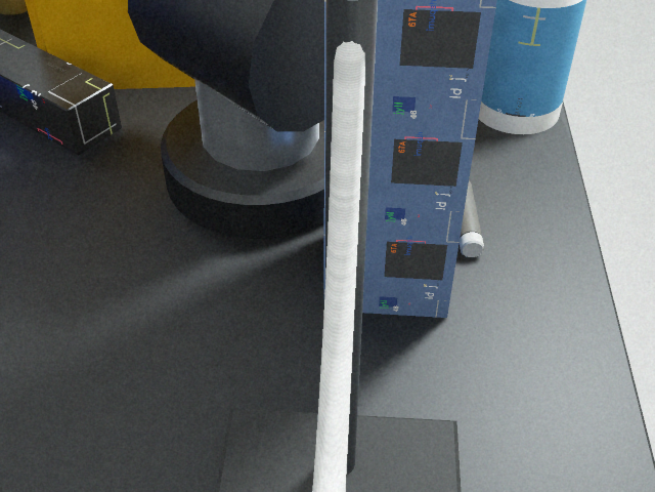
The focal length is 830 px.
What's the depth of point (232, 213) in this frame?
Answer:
The depth is 491mm.
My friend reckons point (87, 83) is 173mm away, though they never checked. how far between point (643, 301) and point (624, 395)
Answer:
I'd say 1172mm.
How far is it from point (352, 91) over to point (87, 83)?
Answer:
It comes to 384mm.
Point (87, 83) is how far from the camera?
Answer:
It's roughly 565mm from the lens.
